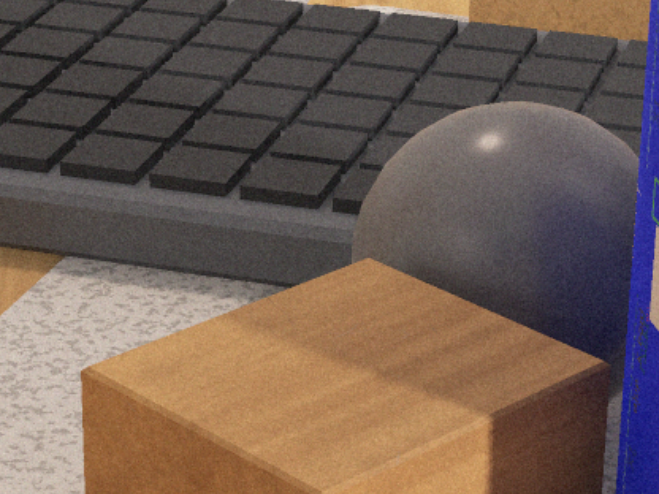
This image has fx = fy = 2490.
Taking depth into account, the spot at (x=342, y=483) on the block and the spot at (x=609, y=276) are 8.3 cm apart.
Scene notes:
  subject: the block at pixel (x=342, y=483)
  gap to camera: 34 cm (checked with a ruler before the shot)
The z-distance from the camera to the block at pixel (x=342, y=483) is 34 cm.
